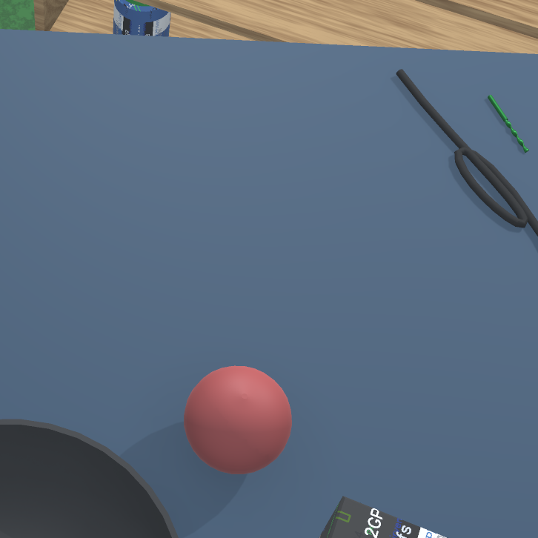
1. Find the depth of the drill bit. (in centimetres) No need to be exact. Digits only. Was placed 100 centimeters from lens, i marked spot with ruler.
100
